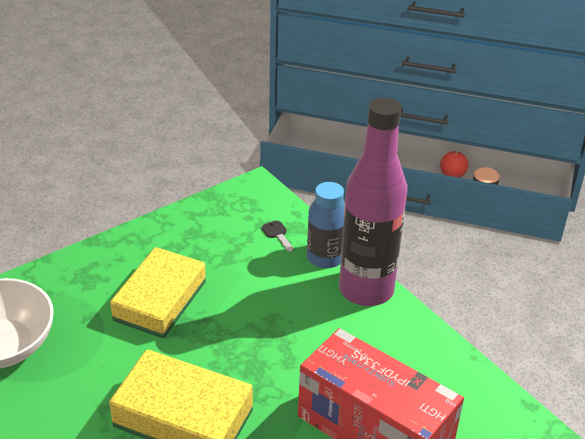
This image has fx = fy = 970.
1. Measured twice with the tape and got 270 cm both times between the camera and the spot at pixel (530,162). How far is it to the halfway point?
135 cm.
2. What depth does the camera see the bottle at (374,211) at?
94.5 cm.
